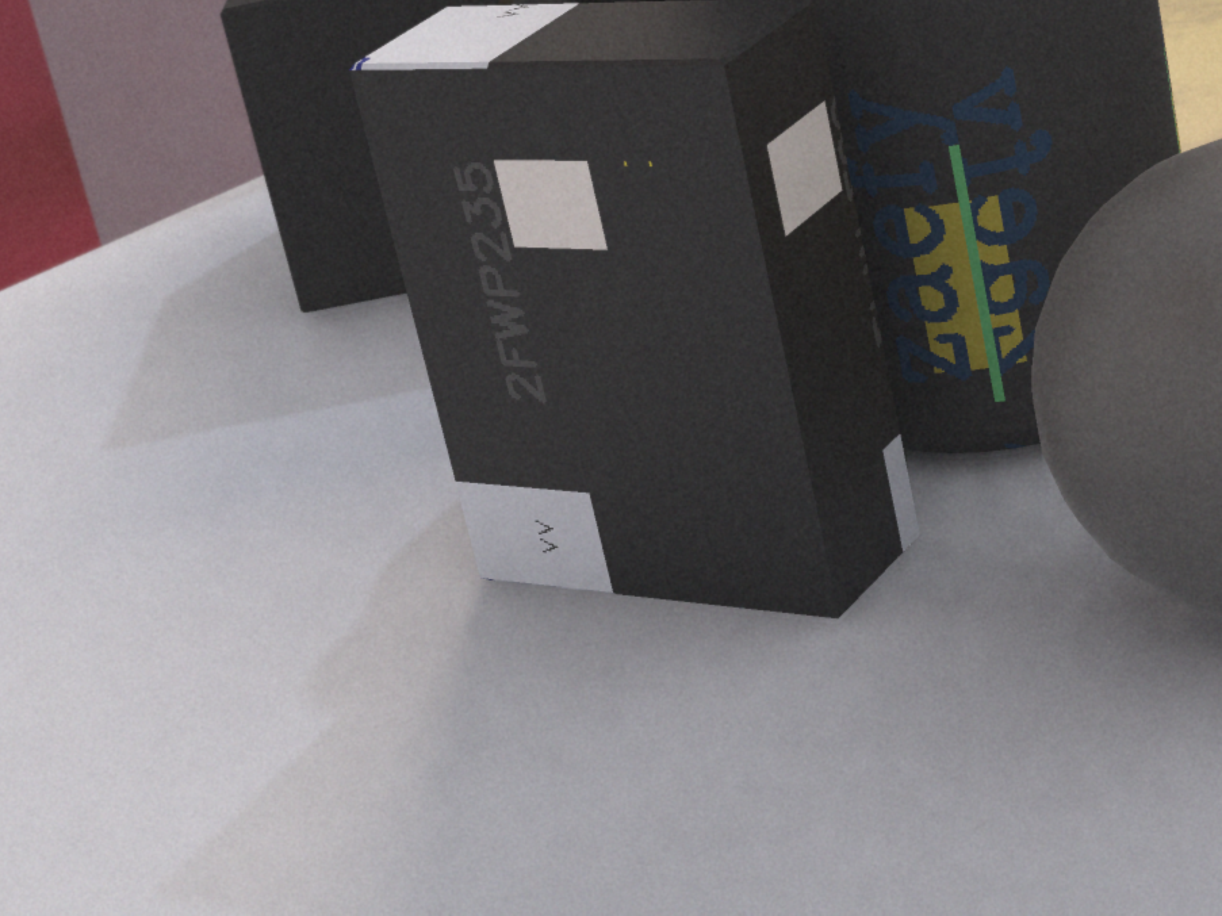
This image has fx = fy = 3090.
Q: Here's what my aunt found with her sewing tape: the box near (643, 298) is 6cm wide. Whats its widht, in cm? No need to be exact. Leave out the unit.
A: 6
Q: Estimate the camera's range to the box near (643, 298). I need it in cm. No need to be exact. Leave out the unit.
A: 38
